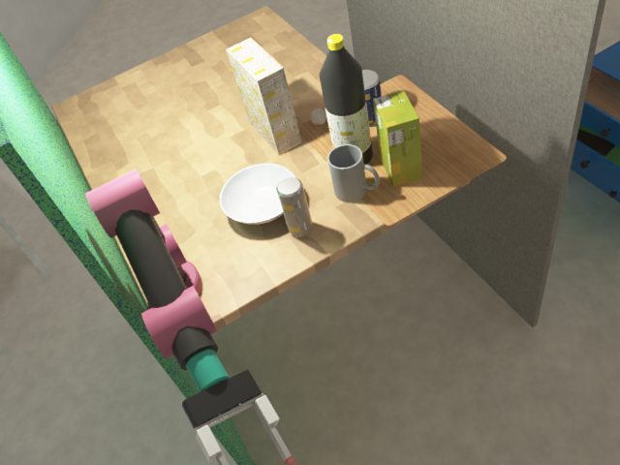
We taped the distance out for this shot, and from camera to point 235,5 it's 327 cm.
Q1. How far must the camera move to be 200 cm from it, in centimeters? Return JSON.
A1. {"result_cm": 127}

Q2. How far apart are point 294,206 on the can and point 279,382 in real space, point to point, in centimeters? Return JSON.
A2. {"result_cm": 92}

